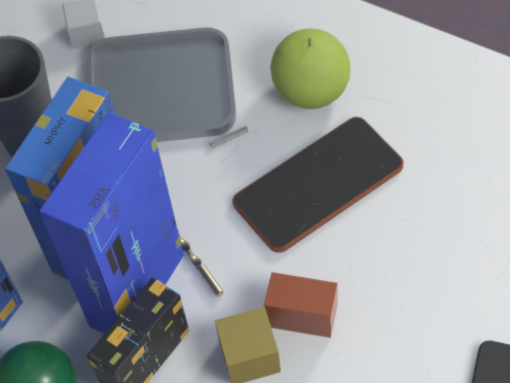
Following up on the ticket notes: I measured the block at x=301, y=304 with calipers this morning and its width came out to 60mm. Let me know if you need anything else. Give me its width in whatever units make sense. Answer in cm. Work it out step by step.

True span = 6.0 cm (from the question)
So the width is 6.0 cm.
